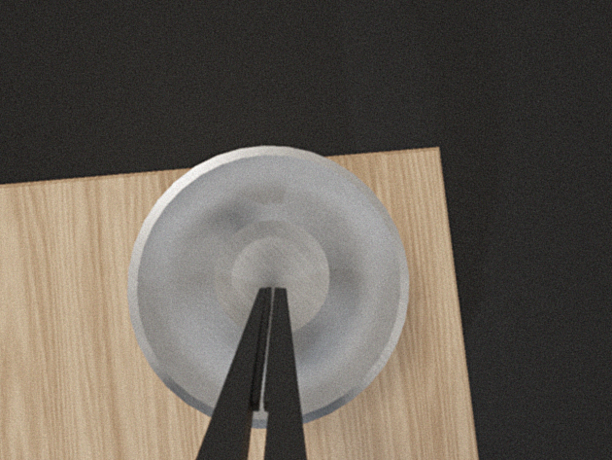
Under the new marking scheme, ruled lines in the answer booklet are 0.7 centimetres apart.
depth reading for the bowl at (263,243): 16.4 centimetres
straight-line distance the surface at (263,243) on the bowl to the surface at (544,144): 93.8 centimetres
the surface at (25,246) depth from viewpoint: 15.9 centimetres
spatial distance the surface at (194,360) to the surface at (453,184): 81.9 centimetres
